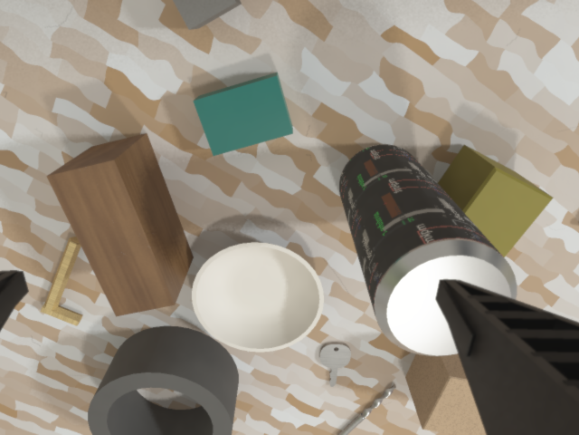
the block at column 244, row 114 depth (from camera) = 24.5cm.
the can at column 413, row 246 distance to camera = 15.6cm.
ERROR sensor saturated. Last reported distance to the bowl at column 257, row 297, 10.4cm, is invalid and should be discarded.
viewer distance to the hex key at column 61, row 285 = 30.5cm.
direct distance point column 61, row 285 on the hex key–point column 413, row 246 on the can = 25.8cm.
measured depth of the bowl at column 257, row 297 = 31.5cm.
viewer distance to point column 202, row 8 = 21.3cm.
